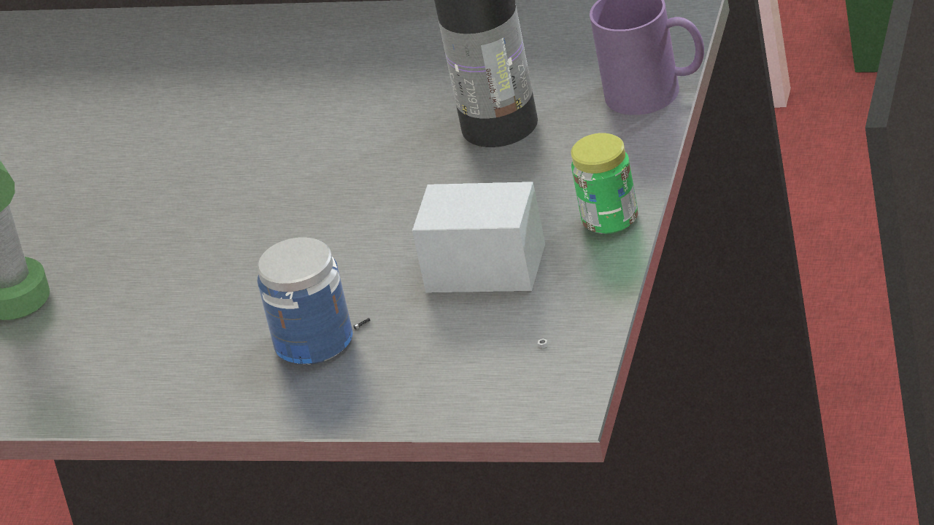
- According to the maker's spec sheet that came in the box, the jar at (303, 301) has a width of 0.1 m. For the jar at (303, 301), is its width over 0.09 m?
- yes
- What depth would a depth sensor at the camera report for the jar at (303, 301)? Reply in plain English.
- The jar at (303, 301) sits 4.94 m from the camera.
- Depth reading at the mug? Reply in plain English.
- The mug is at a depth of 5.27 m.
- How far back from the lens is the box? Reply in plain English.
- Relative to the camera, the box sits at a depth of 5.01 m.
